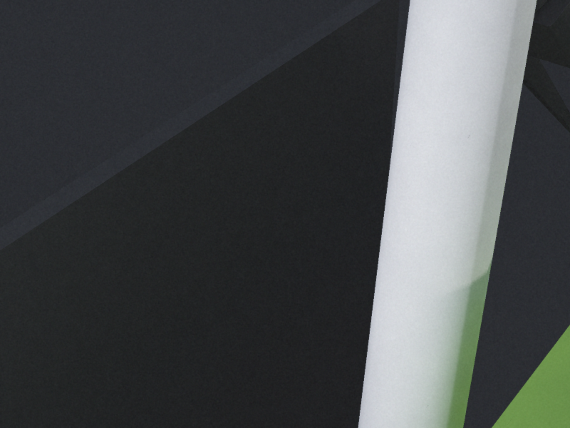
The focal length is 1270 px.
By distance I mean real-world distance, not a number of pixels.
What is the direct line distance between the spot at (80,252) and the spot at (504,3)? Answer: Approx. 59.3cm
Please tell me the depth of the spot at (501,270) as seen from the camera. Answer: Approx. 222.7cm
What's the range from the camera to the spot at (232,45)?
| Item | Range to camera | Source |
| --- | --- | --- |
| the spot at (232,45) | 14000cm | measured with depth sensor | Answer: About 286.6cm, going by the photo. Is 14000cm a typo?
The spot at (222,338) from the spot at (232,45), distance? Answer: Approx. 170.4cm
